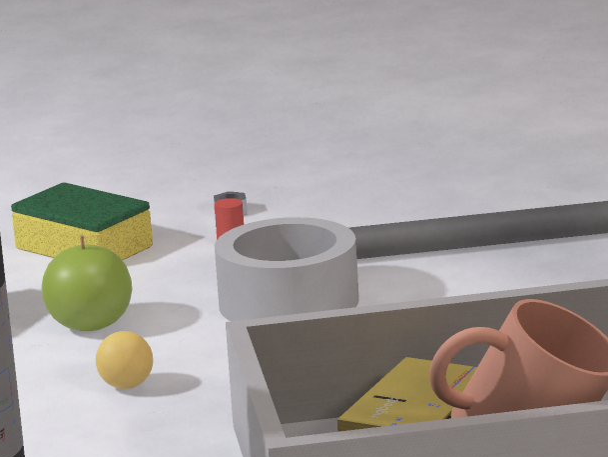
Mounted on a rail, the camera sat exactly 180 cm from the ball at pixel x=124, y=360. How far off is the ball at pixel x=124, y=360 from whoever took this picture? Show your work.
Distance = 180.0 cm (given)
Answer: 180.0 cm
